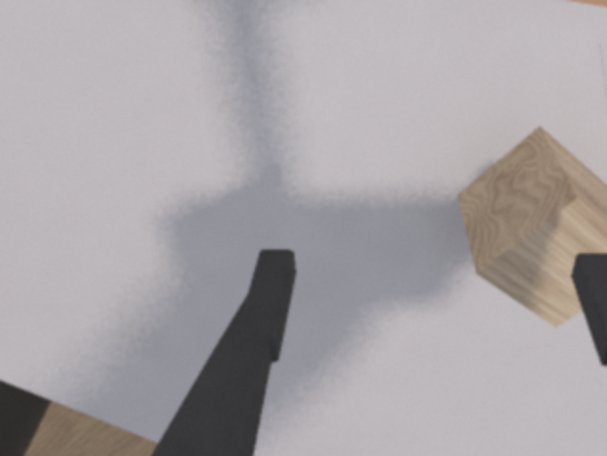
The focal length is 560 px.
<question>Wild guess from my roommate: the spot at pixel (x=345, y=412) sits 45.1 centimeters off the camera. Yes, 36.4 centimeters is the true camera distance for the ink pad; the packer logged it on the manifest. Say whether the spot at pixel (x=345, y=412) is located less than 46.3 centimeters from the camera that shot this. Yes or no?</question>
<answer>yes</answer>
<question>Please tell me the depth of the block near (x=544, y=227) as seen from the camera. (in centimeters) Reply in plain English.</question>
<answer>Relative to the camera, the block near (x=544, y=227) sits at a depth of 15.7 centimeters.</answer>
